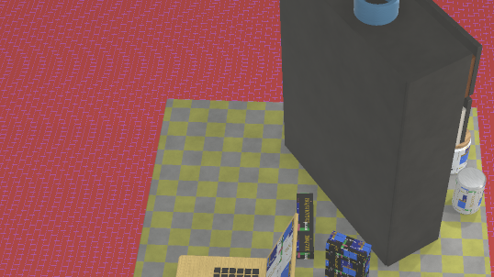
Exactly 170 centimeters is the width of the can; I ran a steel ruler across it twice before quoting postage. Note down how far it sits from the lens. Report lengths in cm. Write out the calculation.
170 centimeters can't be right, so I'll go by the picture.
Real size ≈ 6.8 cm
Endpoints: (455, 188), (482, 193)
Size in pixels = √((482 - 455)² + (193 - 188)²) = 27 px
Focal length ≈ 930 px
Depth = focal length · real size / size in pixels = 930 · 6.8 / 27 = 234.2 cm
